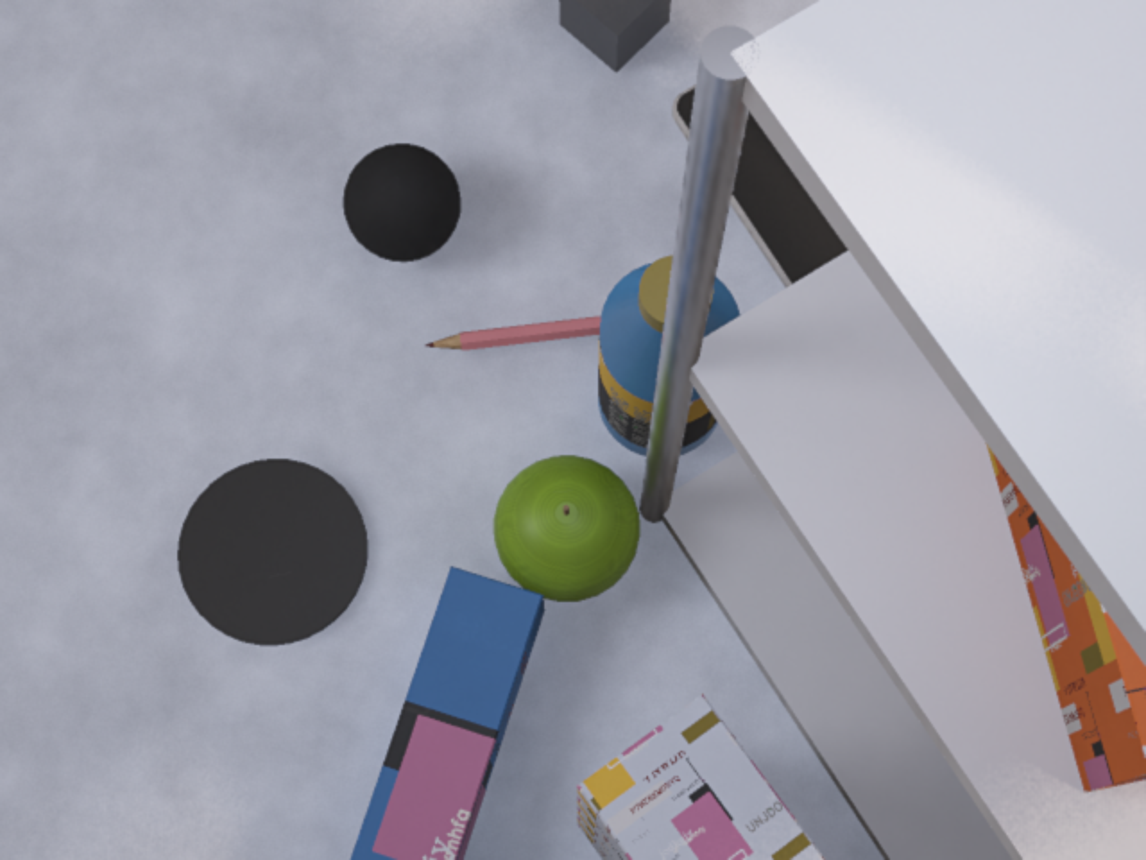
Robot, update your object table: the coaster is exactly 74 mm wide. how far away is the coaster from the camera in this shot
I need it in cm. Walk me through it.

Actual span = 7.4 cm (given)
Endpoints: (205, 619), (340, 483)
Span in pixels = √((340 - 205)² + (619 - 483)²) = 192 px
Focal length ≈ 1850 px
Depth = focal length × actual span / span in pixels = 1850 × 7.4 / 192 = 71.3 cm
